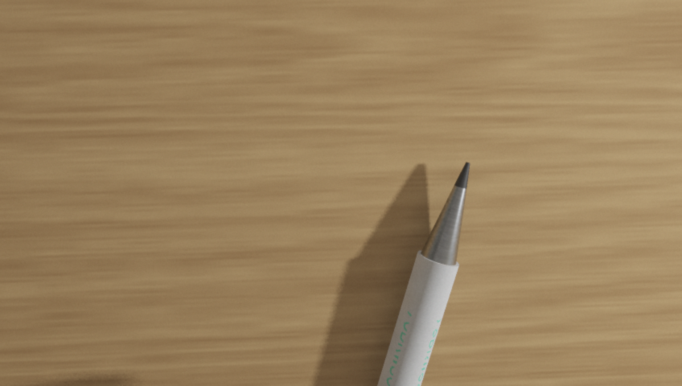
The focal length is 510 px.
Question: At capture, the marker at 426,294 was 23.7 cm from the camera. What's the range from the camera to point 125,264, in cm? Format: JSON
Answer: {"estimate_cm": 25.1}

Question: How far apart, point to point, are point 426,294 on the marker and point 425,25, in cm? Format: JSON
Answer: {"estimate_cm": 12.4}

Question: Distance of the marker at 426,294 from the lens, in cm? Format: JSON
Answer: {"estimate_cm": 23.7}

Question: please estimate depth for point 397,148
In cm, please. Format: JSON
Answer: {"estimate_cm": 24.4}

